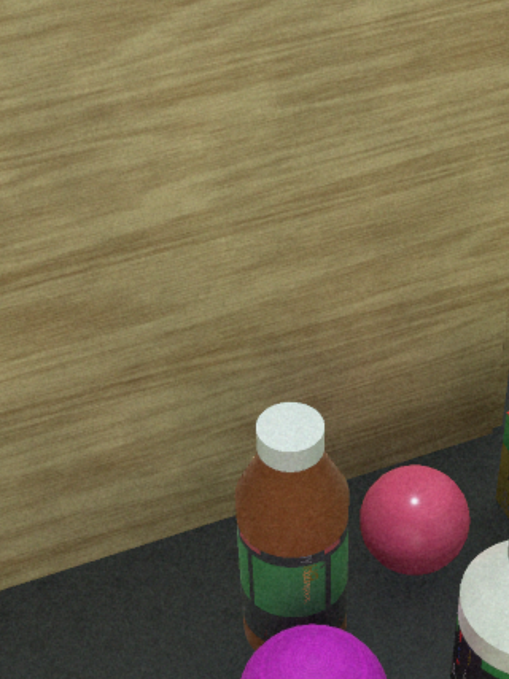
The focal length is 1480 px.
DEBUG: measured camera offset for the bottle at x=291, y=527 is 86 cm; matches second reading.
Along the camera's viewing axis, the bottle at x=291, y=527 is 86 cm out.
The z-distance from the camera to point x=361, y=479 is 107 cm.
